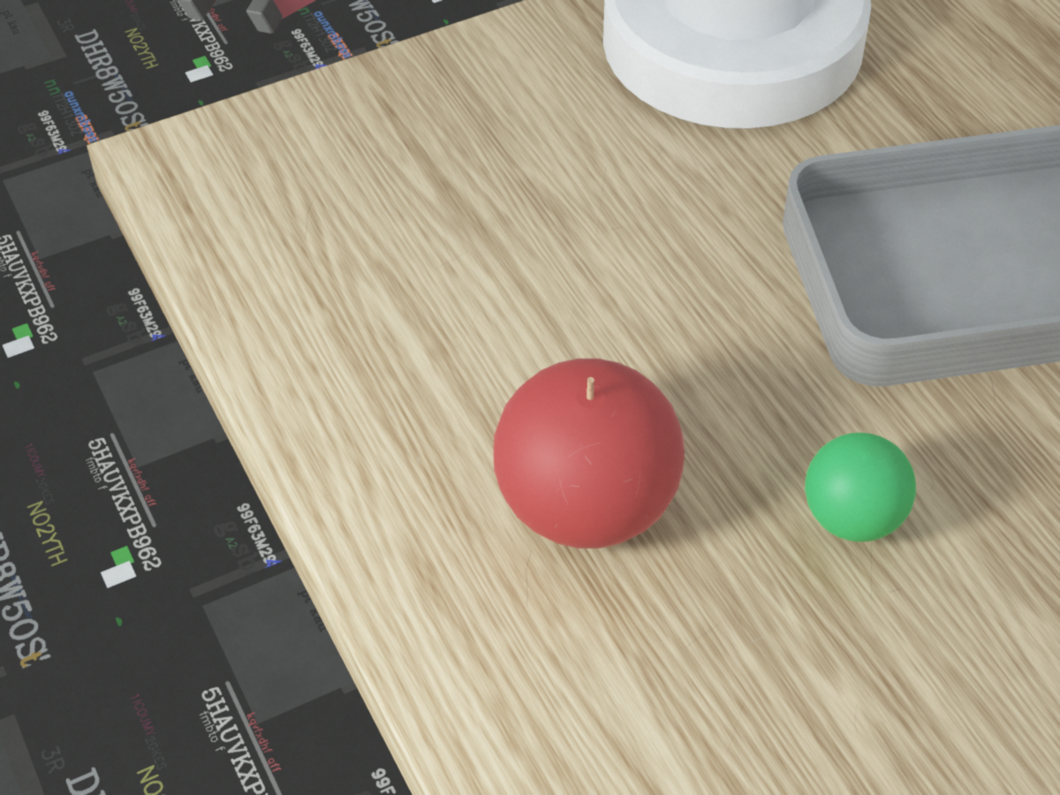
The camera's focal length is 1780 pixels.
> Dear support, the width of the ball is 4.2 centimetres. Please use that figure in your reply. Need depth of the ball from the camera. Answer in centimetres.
About 67.9cm.
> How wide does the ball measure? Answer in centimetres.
4.2cm.
